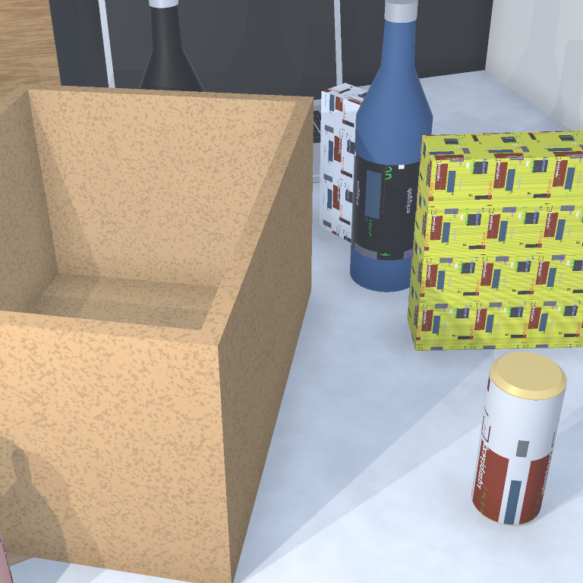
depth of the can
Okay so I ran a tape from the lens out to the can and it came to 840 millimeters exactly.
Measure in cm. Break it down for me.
Distance from the camera ≈ 84.0 cm (from the question)
No estimate is needed, so the answer is 84.0 cm.
